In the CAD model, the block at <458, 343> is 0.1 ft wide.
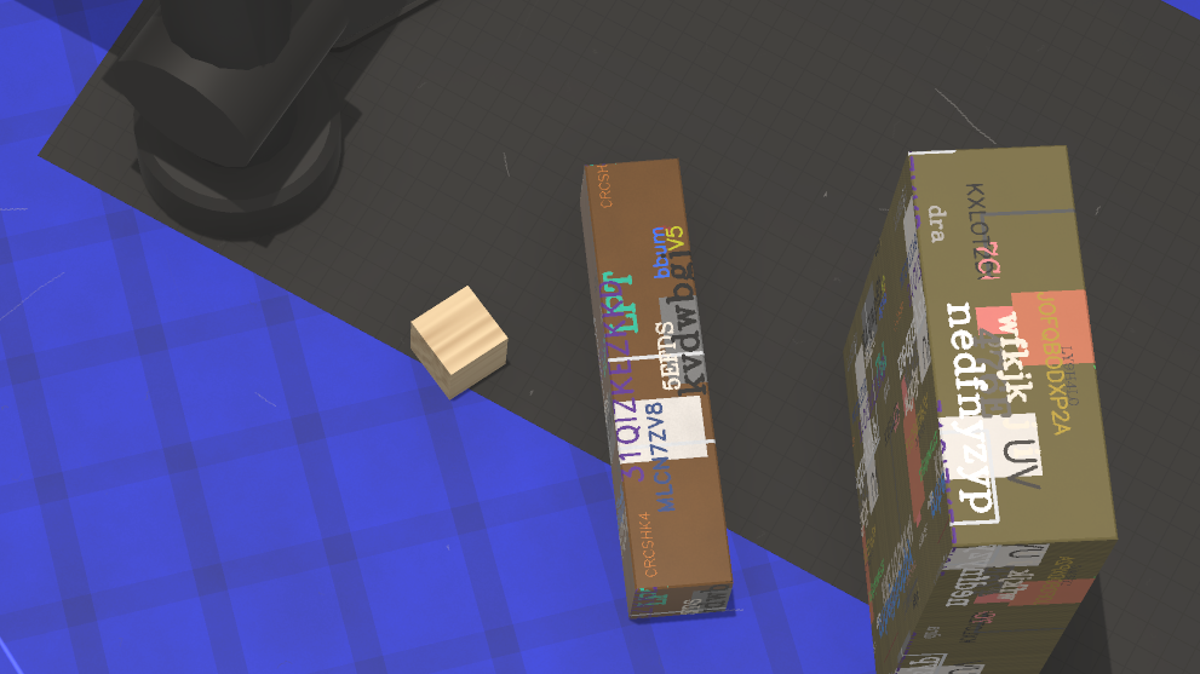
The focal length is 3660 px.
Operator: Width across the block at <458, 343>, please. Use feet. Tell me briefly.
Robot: The span of the block at <458, 343> from edge to edge is 0.1 ft.
